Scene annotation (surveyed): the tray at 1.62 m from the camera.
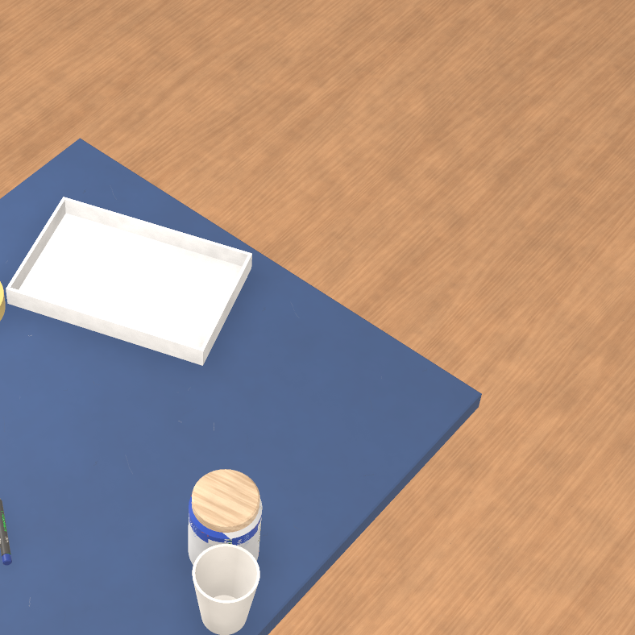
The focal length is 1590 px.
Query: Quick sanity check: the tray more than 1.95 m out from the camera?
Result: No
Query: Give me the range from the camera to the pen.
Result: 1.42 m
